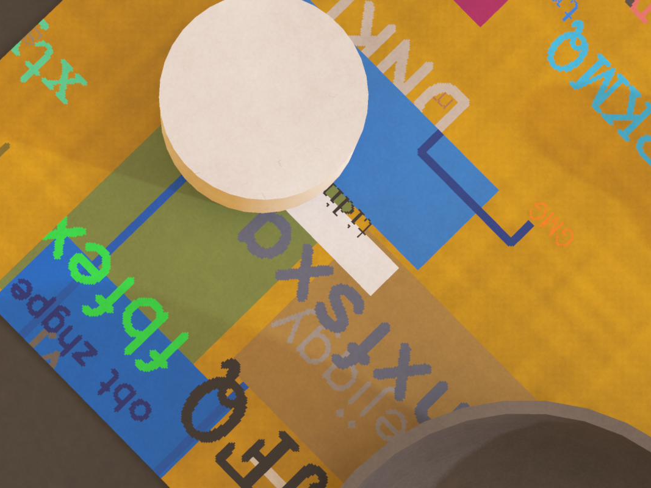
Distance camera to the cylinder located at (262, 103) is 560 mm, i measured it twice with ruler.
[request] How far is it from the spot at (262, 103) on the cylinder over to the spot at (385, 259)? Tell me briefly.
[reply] 46 mm
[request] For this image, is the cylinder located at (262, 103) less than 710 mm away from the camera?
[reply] Yes.
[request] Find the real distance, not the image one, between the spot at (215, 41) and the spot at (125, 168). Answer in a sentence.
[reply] I get 38 mm.
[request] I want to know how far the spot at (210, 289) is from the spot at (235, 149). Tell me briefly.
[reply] Straight line: 36 mm.
